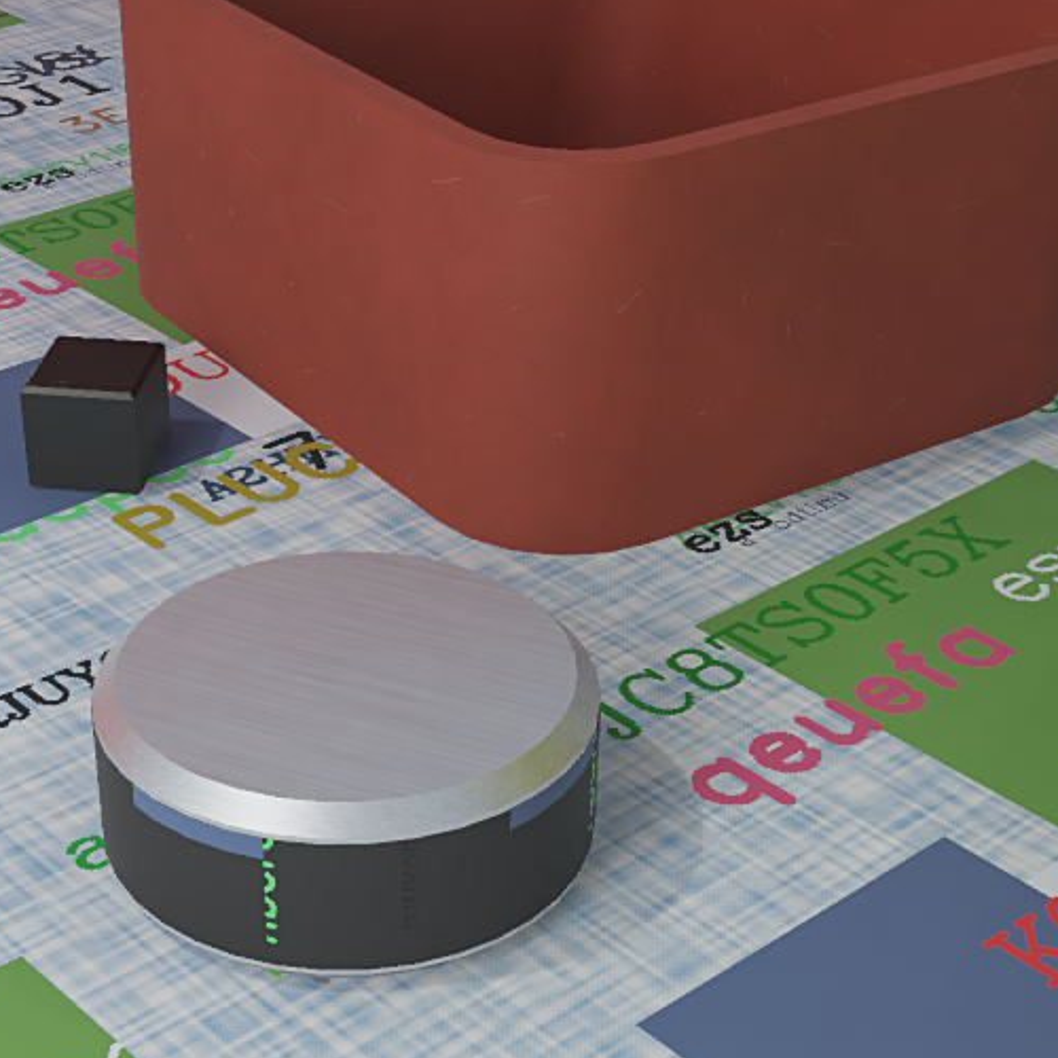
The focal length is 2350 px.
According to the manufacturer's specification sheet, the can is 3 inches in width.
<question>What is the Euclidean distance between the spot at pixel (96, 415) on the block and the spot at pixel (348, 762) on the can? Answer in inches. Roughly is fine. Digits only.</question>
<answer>6</answer>
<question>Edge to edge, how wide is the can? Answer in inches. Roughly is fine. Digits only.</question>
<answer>3</answer>
